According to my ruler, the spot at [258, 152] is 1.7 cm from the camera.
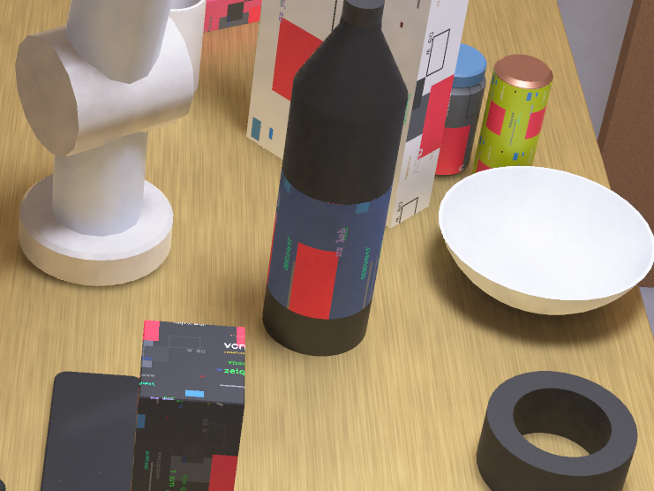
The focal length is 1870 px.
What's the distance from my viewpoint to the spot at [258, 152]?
It looks closer to 1.74 m, so I'd double-check that 1.7 cm.
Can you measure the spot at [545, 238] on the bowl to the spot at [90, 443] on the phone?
About 0.49 m apart.
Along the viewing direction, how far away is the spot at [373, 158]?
Around 1.41 m.
